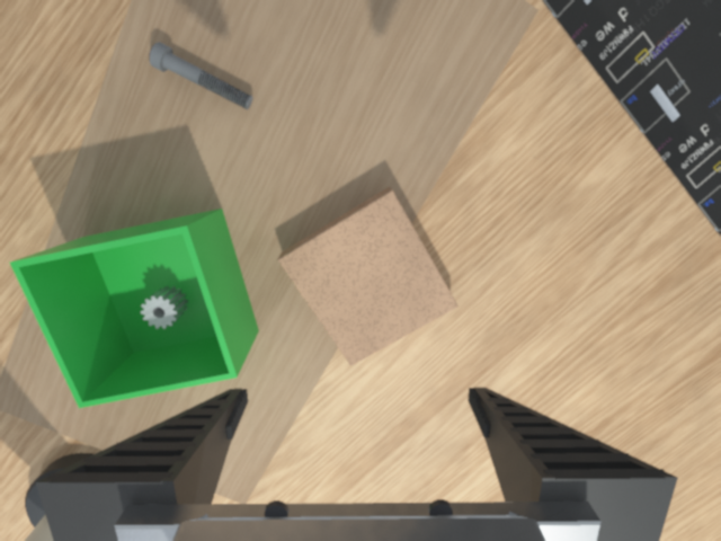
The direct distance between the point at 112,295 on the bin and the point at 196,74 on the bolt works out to 0.173 m.
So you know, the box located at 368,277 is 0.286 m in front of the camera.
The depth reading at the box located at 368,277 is 0.286 m.
